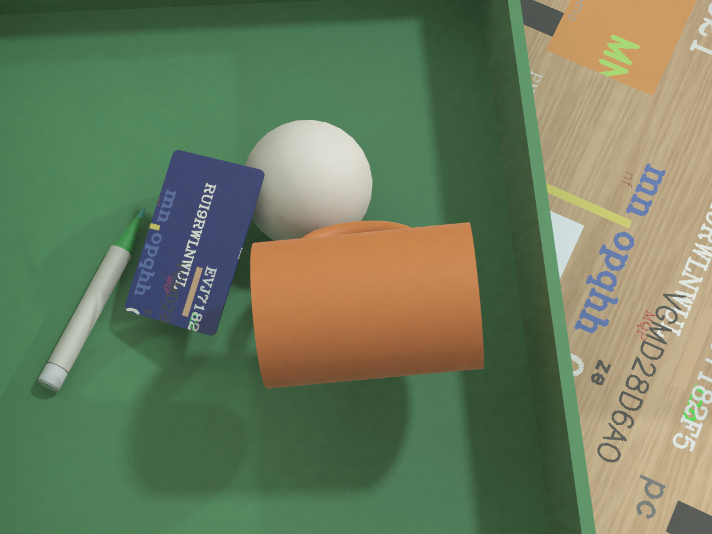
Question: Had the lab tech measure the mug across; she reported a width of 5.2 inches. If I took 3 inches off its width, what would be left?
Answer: It works out to 2.2 inches.

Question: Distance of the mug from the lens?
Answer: The depth is 33.8 inches.

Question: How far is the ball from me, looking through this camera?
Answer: The depth is 37.9 inches.

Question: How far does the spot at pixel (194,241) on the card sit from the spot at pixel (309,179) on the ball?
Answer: 3.5 inches

